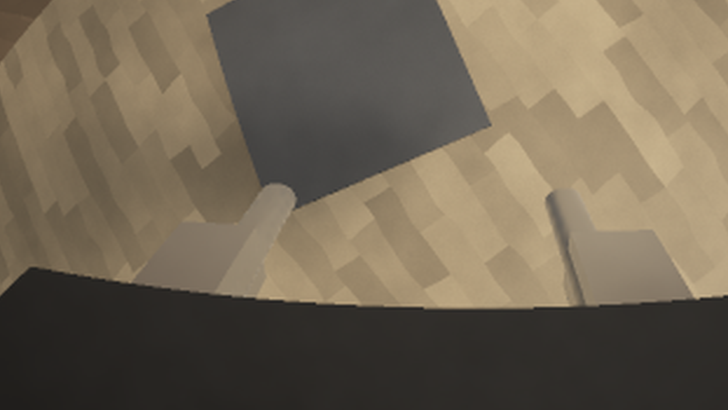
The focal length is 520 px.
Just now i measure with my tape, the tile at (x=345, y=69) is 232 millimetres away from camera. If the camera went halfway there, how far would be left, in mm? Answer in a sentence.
Going by the figure you gave, it's 116 millimetres.
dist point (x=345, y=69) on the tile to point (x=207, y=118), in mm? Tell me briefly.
Straight line: 77 millimetres.
